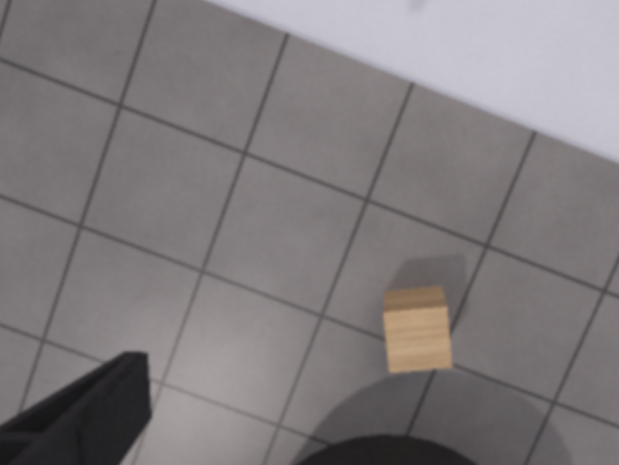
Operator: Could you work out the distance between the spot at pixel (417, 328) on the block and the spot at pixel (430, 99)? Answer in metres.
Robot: 0.08
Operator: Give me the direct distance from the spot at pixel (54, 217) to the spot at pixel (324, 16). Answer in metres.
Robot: 0.123
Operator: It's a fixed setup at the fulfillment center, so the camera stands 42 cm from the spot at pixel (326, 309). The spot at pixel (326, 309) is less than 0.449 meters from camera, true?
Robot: yes
